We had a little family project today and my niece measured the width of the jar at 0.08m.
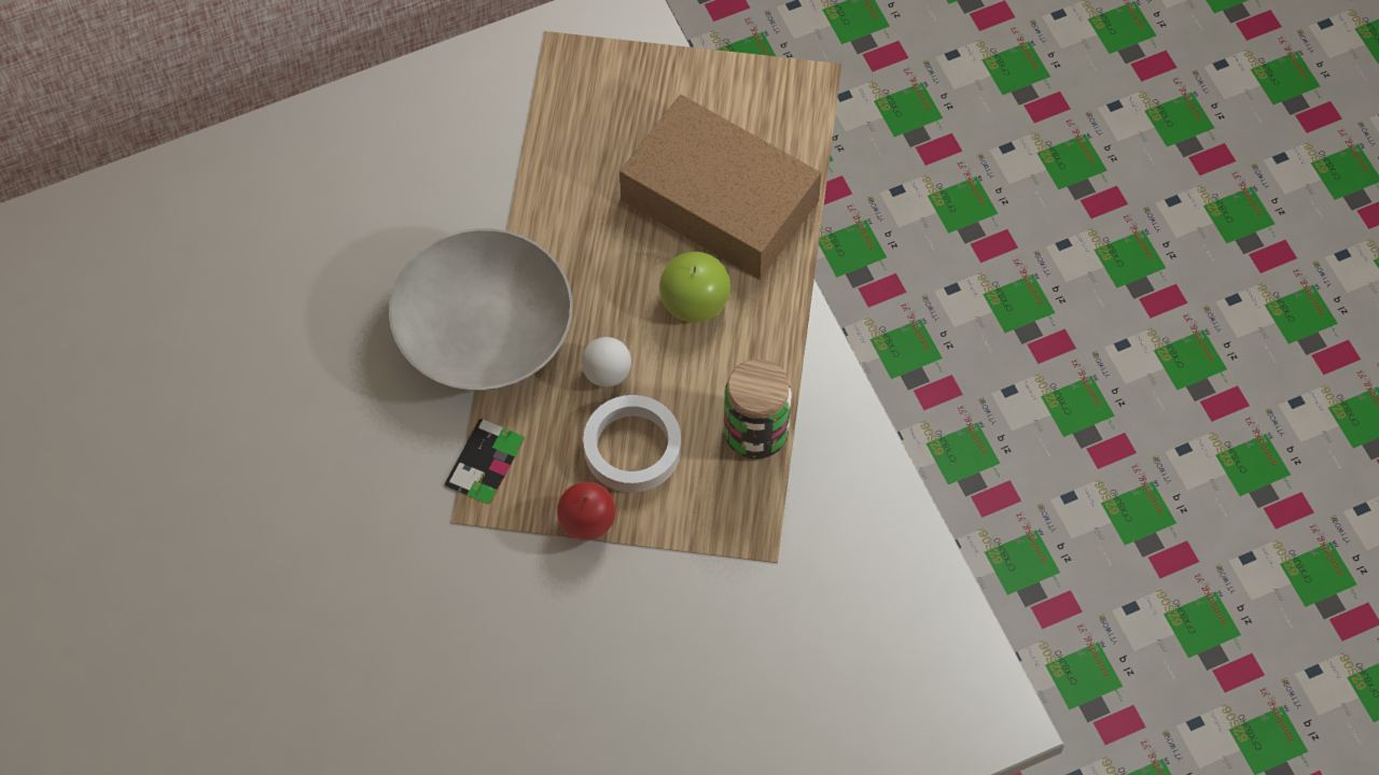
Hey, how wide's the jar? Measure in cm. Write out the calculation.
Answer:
True span = 8.0 cm (from the question)
Answer: 8.0 cm
